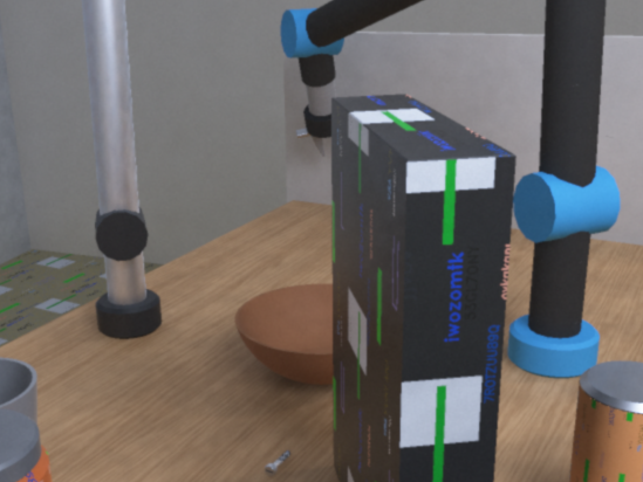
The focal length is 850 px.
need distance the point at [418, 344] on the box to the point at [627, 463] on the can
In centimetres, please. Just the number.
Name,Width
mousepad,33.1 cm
18.9
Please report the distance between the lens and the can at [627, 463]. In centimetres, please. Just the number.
52.5
